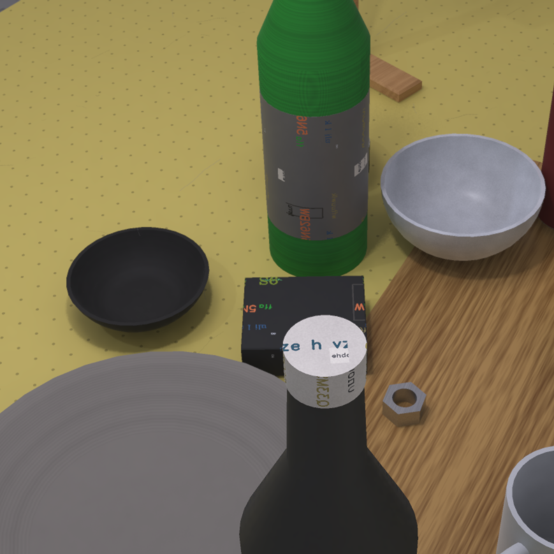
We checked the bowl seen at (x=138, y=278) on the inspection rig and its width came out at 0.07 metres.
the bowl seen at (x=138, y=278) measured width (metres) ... 0.07
